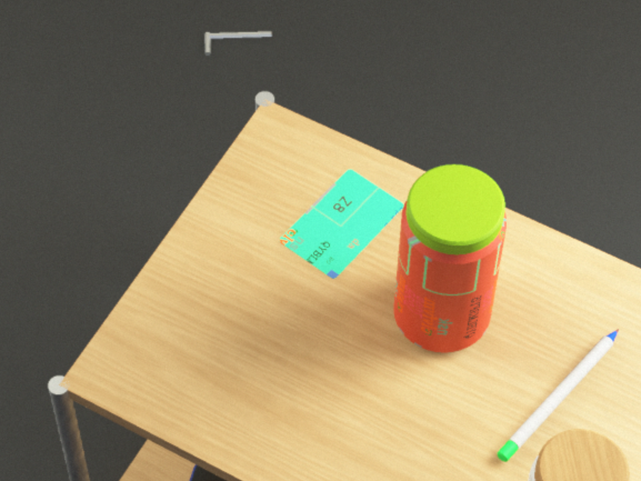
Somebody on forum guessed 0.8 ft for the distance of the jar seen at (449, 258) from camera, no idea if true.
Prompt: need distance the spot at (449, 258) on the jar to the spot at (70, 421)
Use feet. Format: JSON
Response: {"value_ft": 1}

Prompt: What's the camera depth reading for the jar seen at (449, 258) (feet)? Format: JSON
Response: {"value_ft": 4.1}

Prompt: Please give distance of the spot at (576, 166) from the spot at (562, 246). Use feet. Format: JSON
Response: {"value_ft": 1.2}

